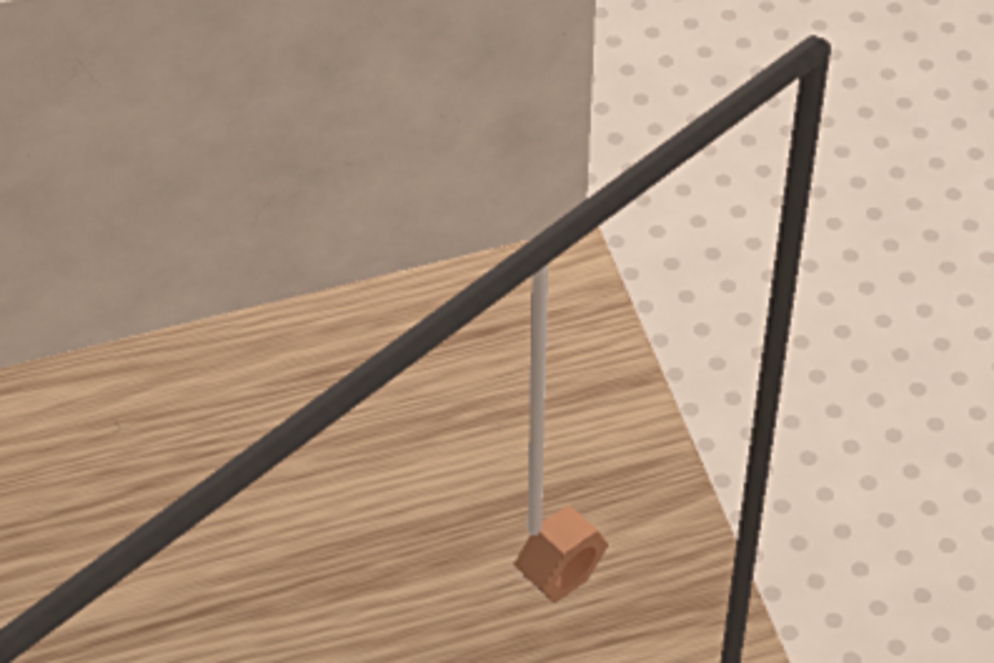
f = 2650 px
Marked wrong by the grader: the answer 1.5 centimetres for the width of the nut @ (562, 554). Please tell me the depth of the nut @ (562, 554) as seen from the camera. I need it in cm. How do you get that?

Actual span ≈ 1.9 cm
Edges: (533, 582), (590, 525)
Apparent span = √((590 − 533)² + (582 − 525)²) = 81 px
Distance = focal length × actual span / apparent span = 2650 × 1.9 / 81 = 62.2 cm
